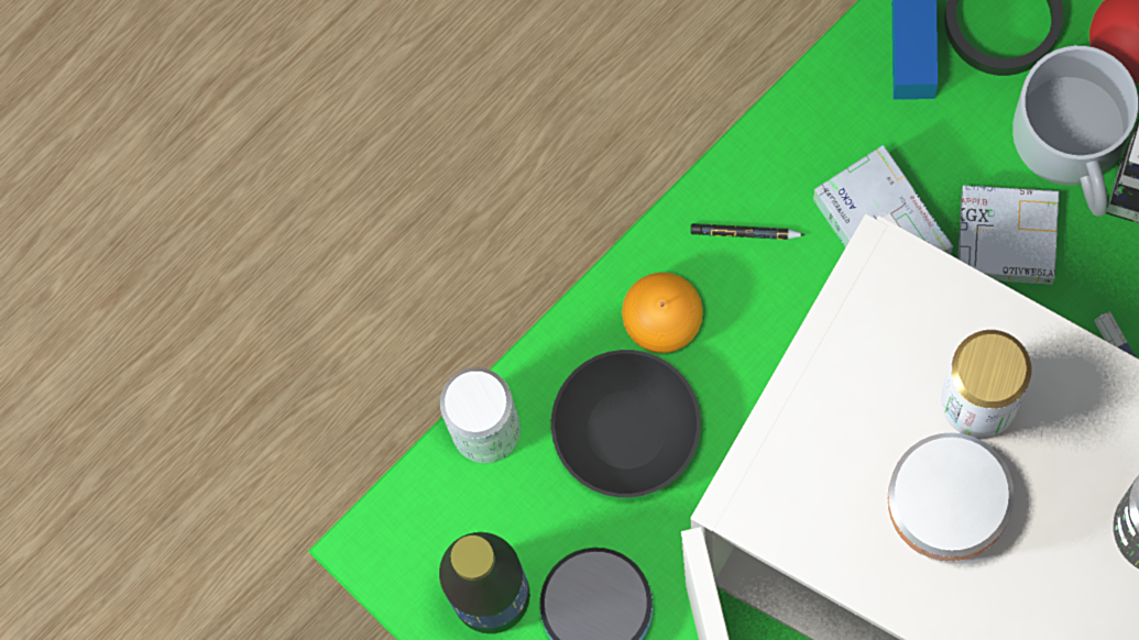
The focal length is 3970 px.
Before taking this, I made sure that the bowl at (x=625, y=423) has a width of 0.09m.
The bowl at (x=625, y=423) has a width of 0.09m.
